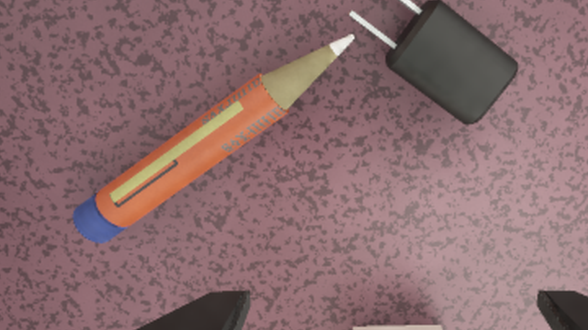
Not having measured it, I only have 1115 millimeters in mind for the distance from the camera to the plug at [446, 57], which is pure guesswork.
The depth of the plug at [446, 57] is 124 millimeters.
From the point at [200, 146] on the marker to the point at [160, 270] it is 60 millimeters.
